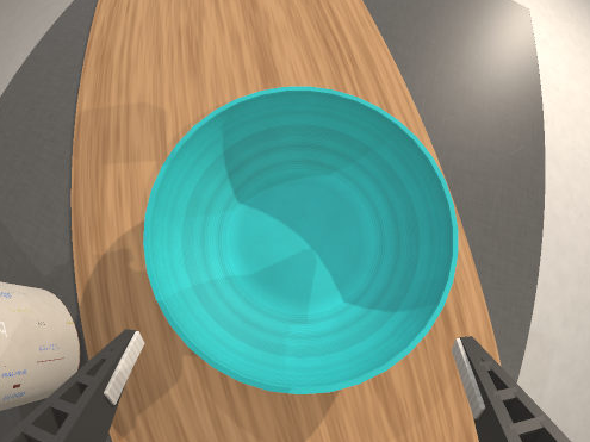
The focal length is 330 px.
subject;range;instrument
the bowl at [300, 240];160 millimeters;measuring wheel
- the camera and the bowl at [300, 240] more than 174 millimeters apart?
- Nope
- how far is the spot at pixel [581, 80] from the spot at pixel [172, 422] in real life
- About 1797 millimeters
